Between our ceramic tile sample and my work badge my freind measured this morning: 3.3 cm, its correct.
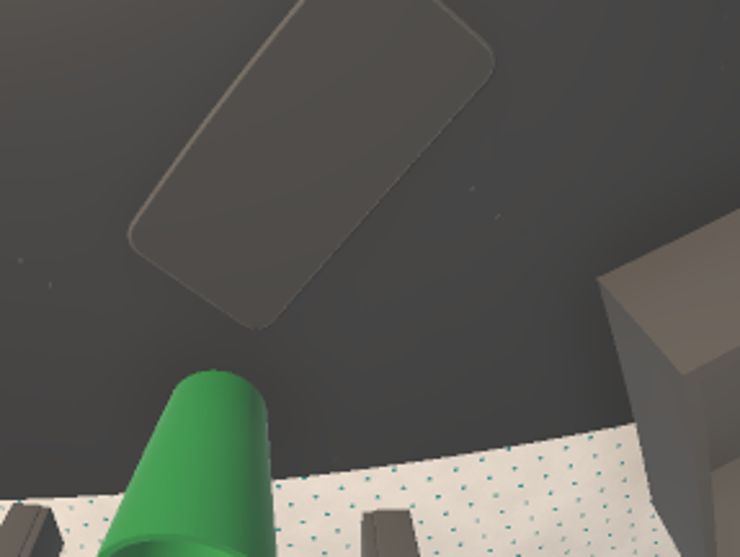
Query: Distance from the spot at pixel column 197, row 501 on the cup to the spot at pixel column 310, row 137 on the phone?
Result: 14 cm
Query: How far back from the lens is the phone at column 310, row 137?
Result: 24.3 cm
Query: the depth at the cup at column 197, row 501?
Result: 20.1 cm
